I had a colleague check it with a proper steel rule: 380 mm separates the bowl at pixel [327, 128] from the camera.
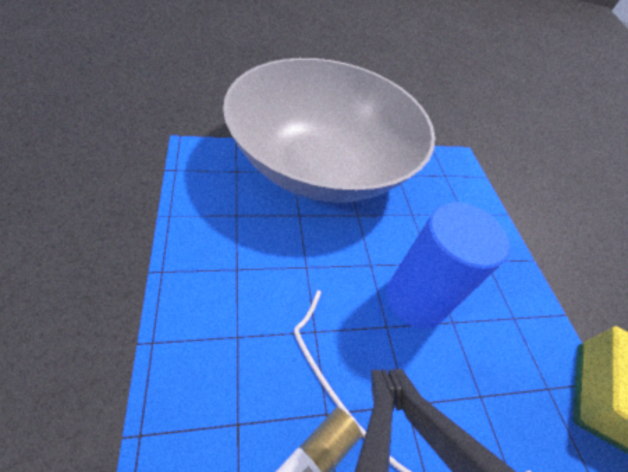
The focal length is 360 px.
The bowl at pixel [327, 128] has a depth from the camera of 380 mm.
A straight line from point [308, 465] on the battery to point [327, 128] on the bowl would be 304 mm long.
